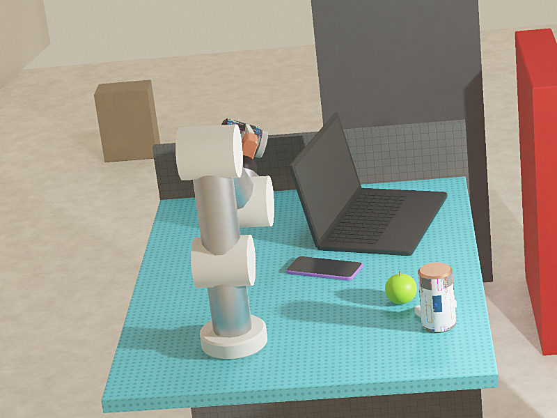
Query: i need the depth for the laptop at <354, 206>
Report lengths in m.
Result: about 3.47 m
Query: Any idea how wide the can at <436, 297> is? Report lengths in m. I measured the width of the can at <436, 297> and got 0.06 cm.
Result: I think there's been a mix-up: it looks like 0.06 m, not 0.06 cm.
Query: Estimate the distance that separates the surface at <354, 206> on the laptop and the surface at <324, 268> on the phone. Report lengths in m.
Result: about 0.3 m
